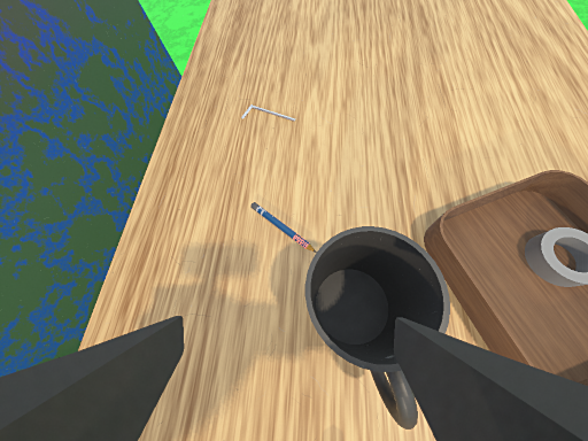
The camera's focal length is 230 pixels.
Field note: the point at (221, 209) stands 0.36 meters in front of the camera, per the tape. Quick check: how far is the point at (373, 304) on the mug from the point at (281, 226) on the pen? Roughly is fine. Approximately 0.15 meters.
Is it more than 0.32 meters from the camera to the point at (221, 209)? Yes.
